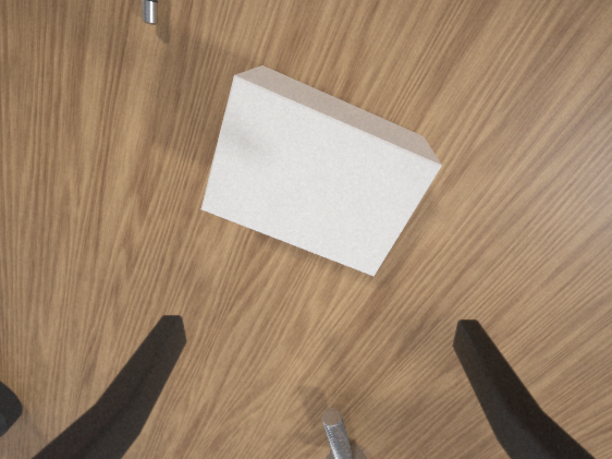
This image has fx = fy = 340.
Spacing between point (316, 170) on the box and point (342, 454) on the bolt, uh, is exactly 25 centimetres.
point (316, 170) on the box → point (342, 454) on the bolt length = 25 centimetres.
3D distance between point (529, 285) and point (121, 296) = 28 centimetres.
